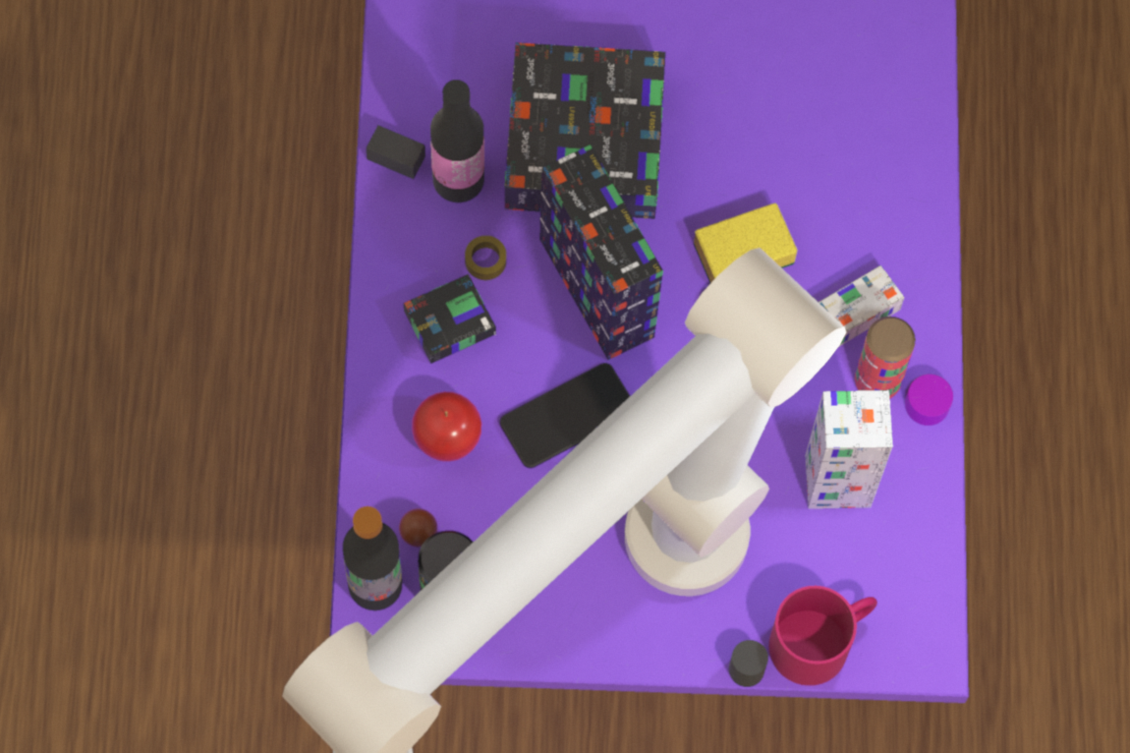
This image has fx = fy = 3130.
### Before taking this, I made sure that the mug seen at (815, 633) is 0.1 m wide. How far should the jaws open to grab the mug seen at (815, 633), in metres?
0.1 m

